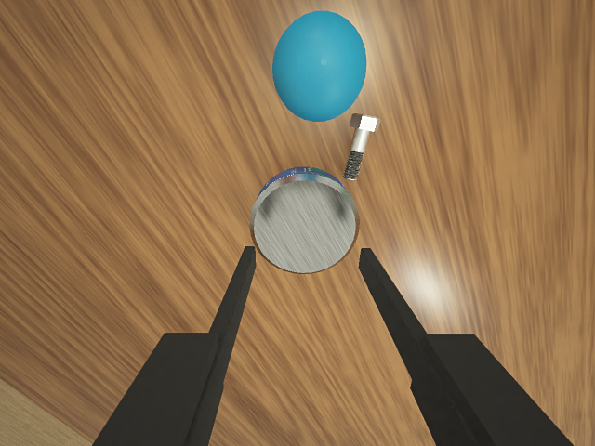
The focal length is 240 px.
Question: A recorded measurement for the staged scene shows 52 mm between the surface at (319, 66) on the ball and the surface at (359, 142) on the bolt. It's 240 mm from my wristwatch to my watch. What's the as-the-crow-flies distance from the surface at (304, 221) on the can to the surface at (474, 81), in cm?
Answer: Straight line: 12.3 cm.

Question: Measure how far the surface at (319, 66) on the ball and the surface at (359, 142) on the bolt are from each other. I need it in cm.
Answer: I get 5.2 cm.

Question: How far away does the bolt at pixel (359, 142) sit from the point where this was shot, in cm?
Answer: 13.7 cm.

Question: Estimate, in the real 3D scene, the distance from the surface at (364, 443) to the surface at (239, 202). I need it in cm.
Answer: Straight line: 31.2 cm.

